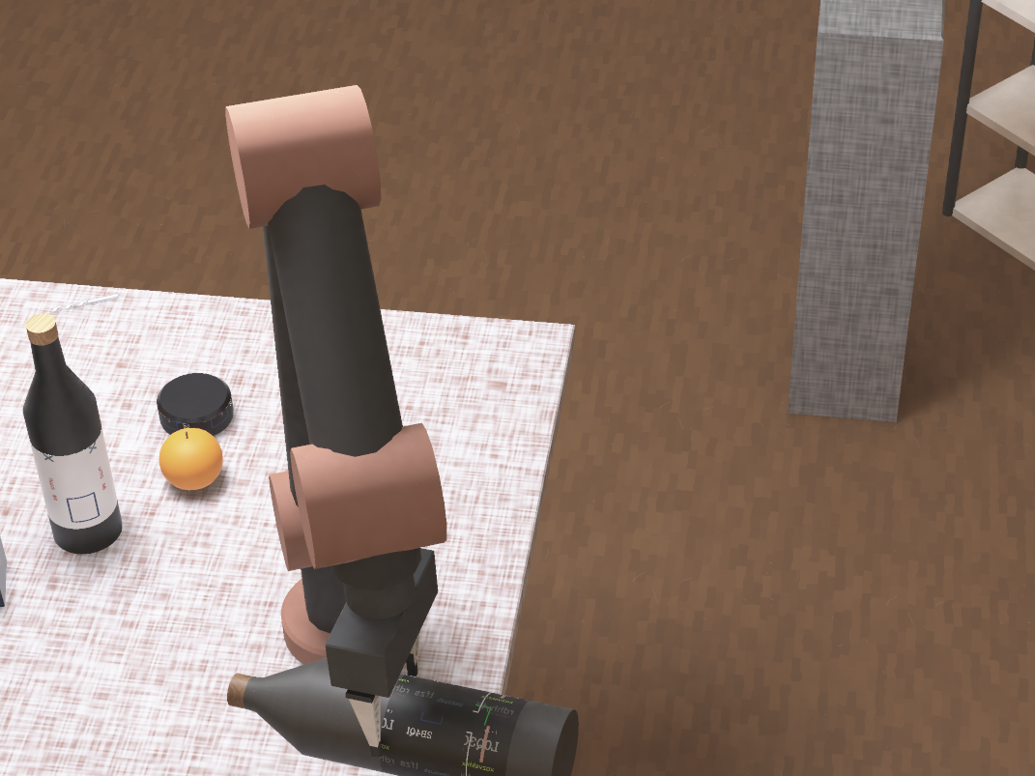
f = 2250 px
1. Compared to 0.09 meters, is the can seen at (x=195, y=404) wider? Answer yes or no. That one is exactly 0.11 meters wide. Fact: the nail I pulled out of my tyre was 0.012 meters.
Yes
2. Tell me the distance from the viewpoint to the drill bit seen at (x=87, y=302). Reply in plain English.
Along the camera's viewing axis, the drill bit seen at (x=87, y=302) is 3.53 meters out.
